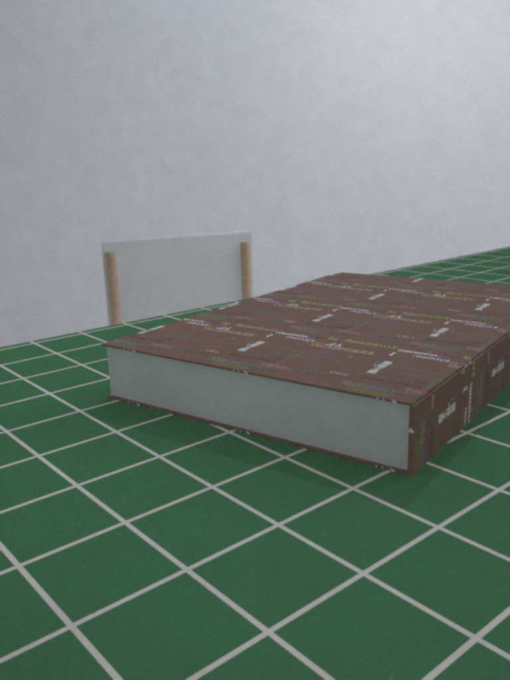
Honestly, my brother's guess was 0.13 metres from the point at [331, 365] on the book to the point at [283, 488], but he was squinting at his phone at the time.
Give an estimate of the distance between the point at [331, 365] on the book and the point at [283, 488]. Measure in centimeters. Approximately 6.8 cm.
